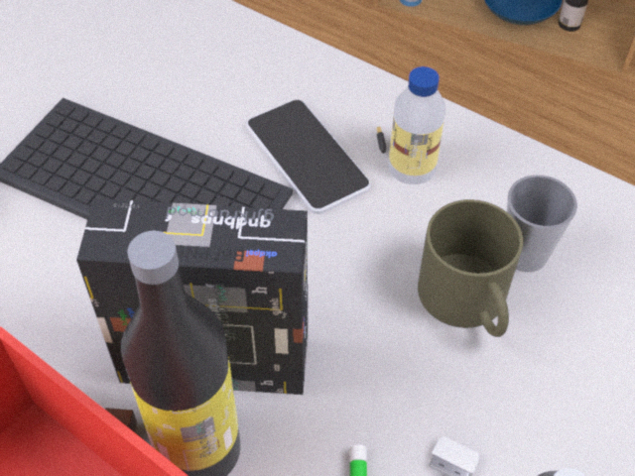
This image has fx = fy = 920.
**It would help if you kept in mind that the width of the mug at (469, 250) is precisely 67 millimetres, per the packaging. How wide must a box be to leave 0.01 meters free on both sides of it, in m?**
0.087 meters

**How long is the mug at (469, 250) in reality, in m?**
0.097 meters

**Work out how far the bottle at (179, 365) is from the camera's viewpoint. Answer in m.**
0.505 meters

